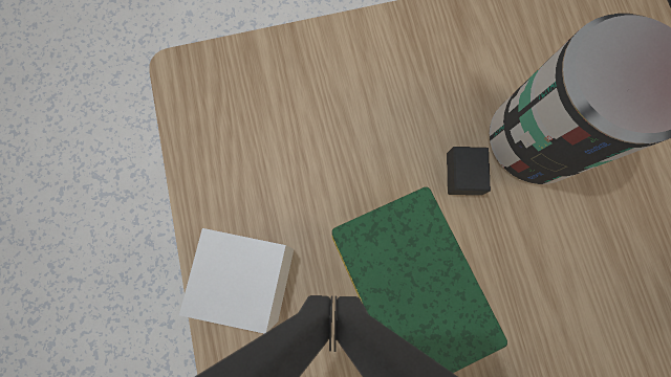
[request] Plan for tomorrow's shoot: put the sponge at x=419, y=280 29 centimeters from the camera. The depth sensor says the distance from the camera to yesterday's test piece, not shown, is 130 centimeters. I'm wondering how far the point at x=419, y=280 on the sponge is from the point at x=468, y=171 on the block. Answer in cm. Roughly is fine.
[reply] About 9 centimeters.
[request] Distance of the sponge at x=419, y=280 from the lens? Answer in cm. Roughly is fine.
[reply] About 25 centimeters.
